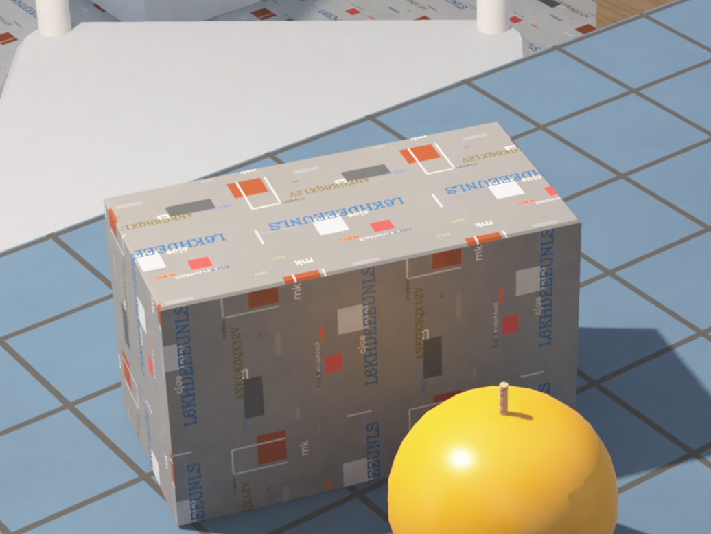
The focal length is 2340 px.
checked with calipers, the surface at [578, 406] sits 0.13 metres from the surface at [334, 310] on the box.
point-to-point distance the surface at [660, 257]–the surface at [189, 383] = 0.26 metres
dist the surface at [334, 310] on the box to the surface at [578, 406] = 0.13 metres
